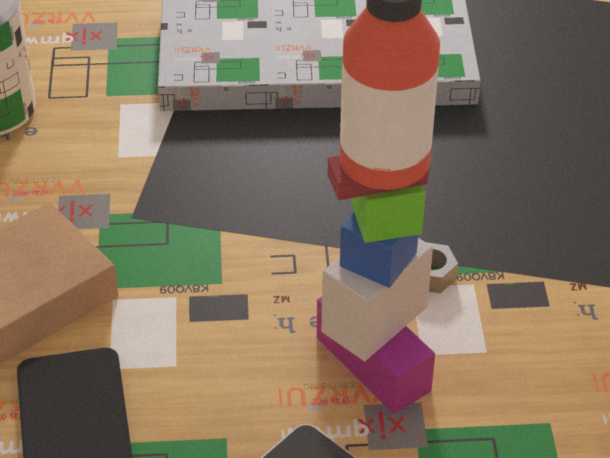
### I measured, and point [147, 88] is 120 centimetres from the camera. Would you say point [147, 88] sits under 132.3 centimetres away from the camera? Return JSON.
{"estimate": true}

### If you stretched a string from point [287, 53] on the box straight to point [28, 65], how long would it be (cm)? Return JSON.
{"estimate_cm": 20.4}

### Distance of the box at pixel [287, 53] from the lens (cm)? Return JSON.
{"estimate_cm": 119.2}

